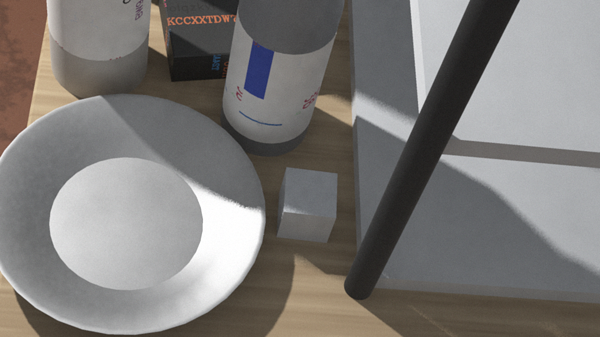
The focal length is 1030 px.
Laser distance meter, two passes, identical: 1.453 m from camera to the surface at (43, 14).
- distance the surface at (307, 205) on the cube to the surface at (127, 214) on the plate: 0.104 m
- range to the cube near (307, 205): 0.586 m
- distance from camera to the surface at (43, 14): 1.453 m
